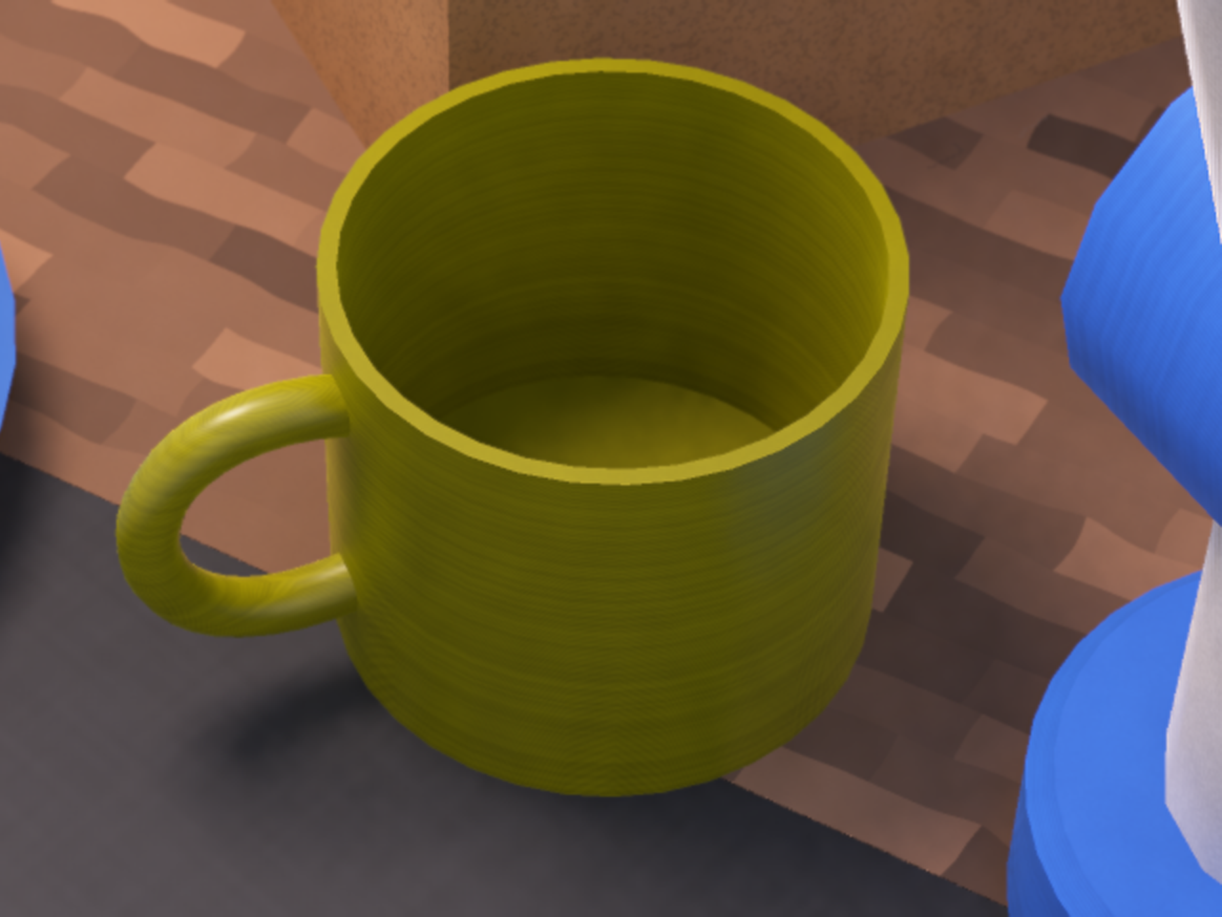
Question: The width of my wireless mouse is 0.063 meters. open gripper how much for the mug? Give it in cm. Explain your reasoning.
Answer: Distance from the camera ≈ 59.6 cm
Edge pixels: (318, 285), (877, 554)
Span in pixels = √((877 − 318)² + (554 − 285)²) = 620 px
Focal length ≈ 3830 px
Physical span = distance from the camera × span in pixels / focal length = 59.6 × 620 / 3830 = 9.6 cm
